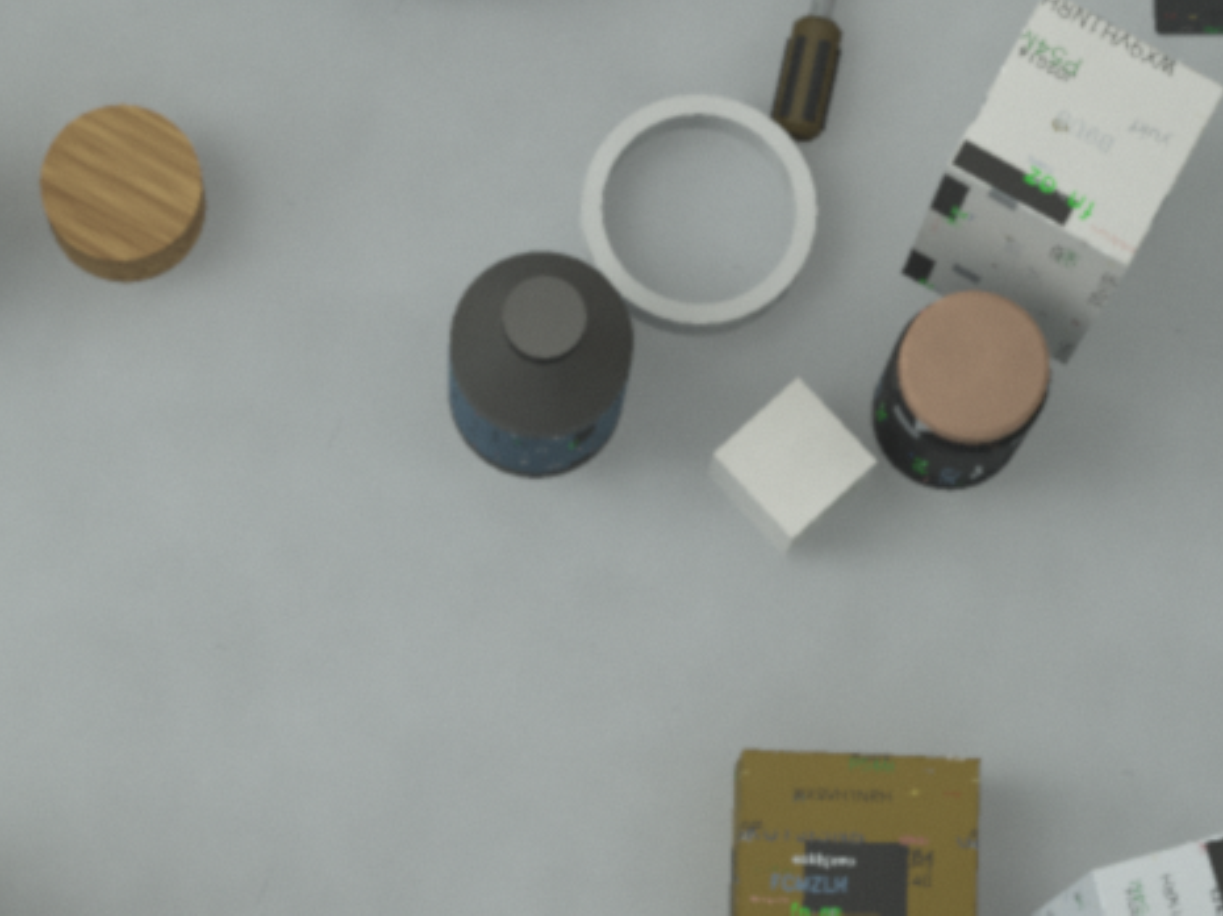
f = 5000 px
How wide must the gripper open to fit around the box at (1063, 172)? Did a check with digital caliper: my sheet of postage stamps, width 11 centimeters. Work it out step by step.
Distance from the camera ≈ 179.0 cm
Edge pixels: (968, 127), (1147, 227)
Size in pixels = √((1147 − 968)² + (227 − 127)²) = 205 px
Physical size = distance from the camera × size in pixels ÷ focal length = 179.0 × 205 ÷ 5000 = 7.3 cm
